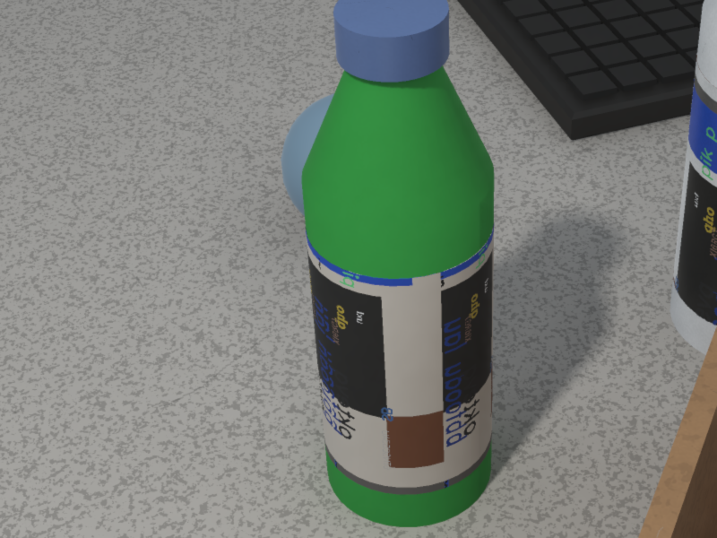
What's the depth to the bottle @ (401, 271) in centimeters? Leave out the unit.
39.4

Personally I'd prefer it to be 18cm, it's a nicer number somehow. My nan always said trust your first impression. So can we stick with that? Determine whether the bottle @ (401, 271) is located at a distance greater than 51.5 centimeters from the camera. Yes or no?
no

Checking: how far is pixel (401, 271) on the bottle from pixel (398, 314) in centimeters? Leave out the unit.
1.5

